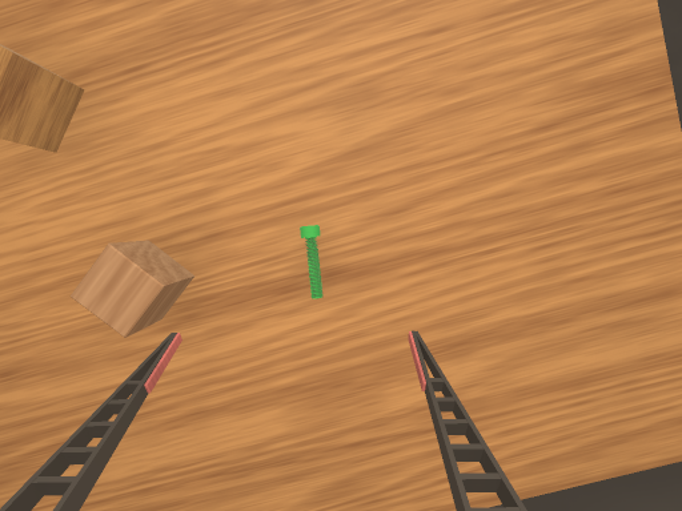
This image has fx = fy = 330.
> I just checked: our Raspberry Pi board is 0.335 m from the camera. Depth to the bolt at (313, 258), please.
around 0.201 m
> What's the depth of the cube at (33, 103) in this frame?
around 0.181 m
